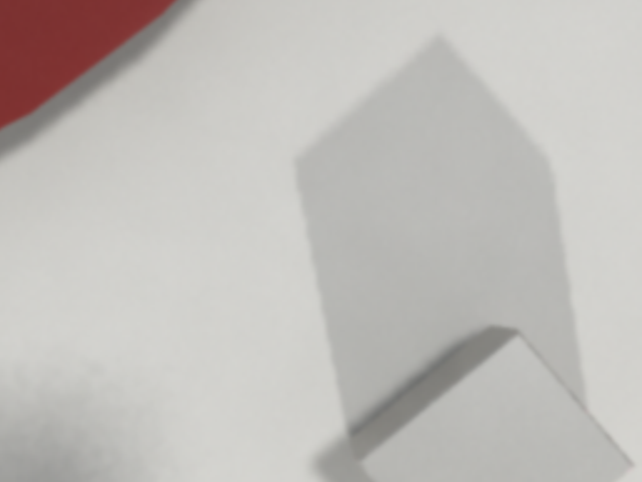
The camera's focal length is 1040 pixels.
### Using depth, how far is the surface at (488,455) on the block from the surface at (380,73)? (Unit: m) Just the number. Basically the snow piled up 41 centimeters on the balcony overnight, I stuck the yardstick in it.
0.059

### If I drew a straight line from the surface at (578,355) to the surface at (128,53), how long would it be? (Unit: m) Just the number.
0.081

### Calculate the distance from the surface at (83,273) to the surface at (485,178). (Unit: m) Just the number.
0.062

